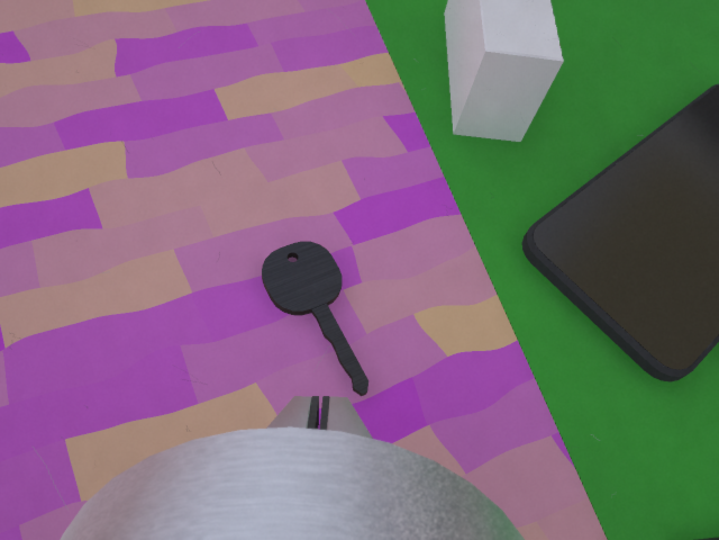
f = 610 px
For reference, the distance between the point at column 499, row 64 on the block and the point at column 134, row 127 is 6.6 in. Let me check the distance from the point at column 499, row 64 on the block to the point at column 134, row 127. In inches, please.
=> 6.6 in
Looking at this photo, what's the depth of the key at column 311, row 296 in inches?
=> about 9.8 in
